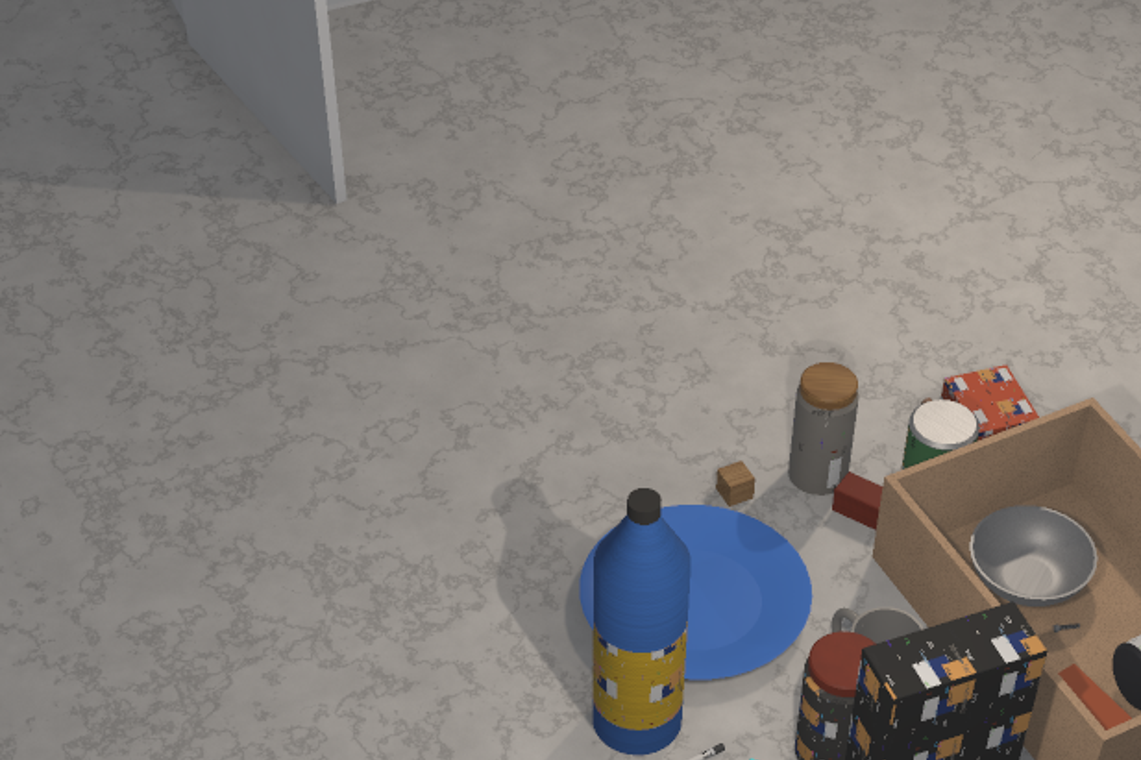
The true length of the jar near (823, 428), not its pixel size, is 15cm.
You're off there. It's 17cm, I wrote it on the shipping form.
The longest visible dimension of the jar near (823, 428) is 17cm.
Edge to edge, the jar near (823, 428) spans 7cm.
